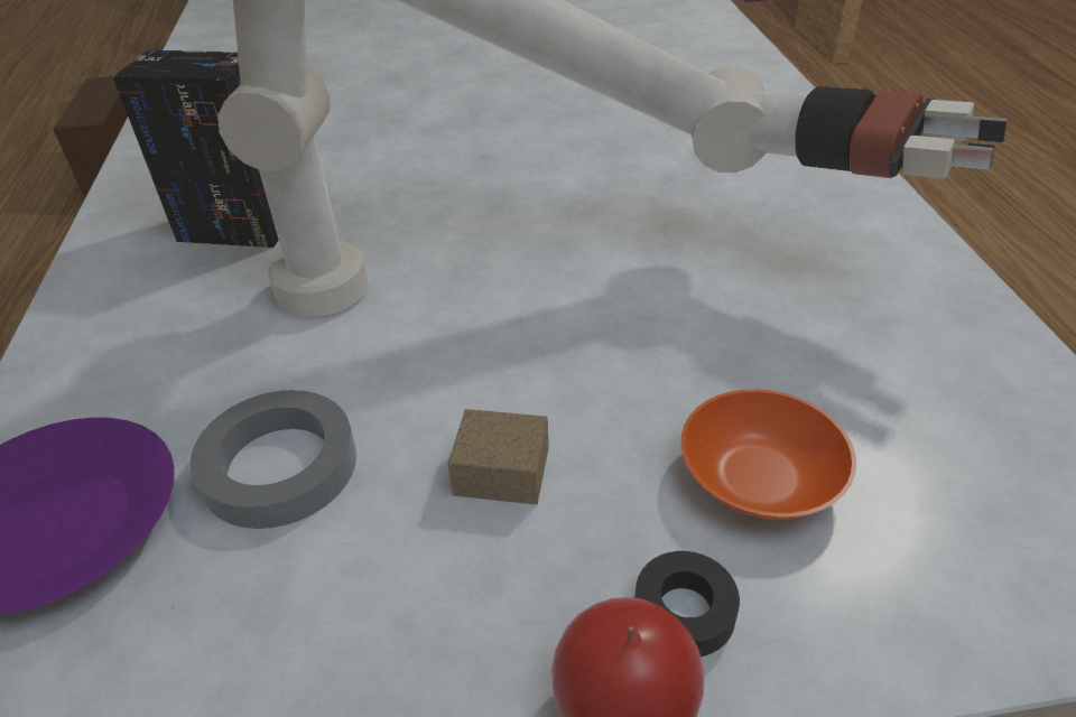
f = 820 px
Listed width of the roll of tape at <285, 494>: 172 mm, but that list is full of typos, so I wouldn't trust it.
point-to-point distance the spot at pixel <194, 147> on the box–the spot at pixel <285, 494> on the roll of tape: 386 mm
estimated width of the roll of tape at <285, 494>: 111 mm
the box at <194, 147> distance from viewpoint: 767 mm
